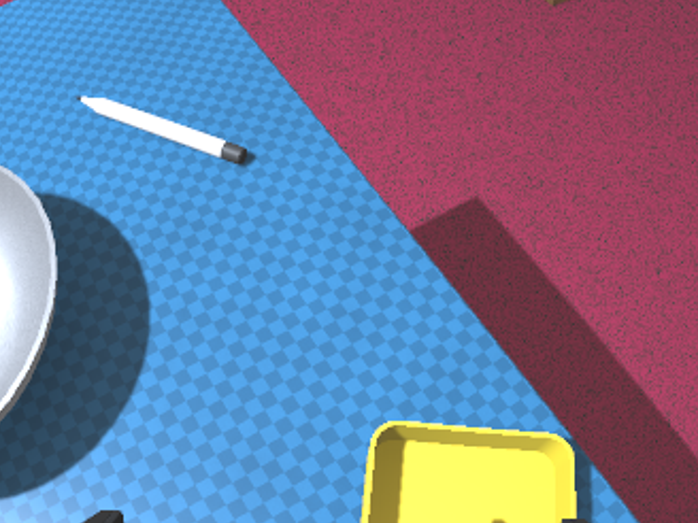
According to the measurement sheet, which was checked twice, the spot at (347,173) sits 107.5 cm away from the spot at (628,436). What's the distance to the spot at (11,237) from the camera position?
40 cm.
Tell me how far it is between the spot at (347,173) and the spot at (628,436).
107.5 cm.
